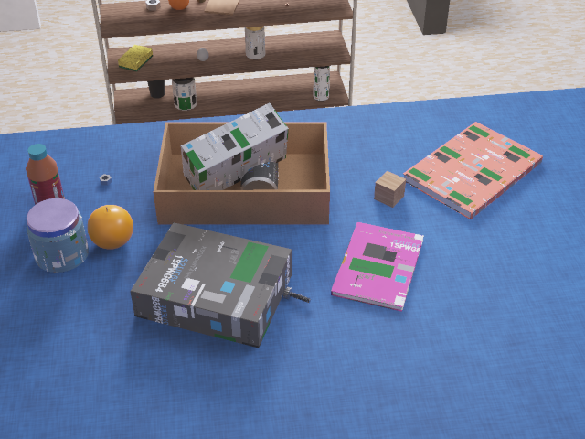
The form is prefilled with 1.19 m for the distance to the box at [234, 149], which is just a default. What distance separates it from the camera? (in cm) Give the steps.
Physical size ≈ 19.7 cm
Edge pixels: (184, 176), (285, 126)
Apparent size = √((285 − 184)² + (176 − 126)²) = 113 px
Focal length ≈ 880 px
Depth = focal length × physical size ÷ apparent size = 880 × 19.7 ÷ 113 = 153.4 cm
